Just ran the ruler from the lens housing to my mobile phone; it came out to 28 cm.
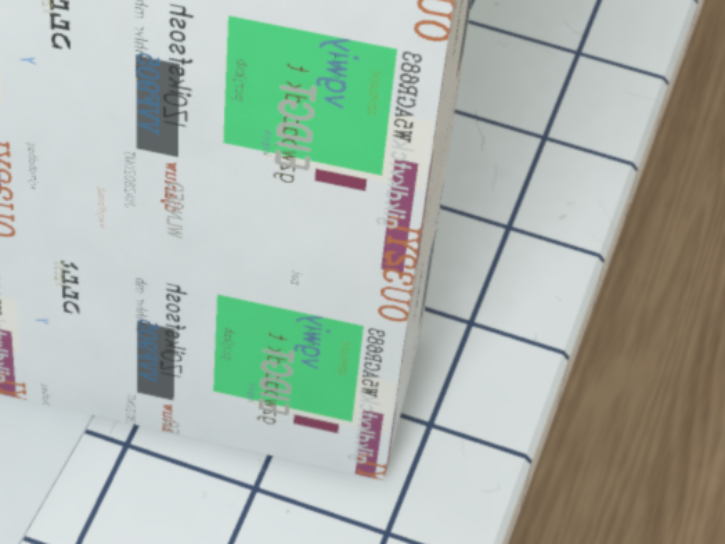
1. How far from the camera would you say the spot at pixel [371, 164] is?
About 56.7 cm
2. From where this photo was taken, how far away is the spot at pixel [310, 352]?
About 63.1 cm
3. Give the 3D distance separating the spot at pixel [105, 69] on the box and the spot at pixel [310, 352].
About 10.8 cm
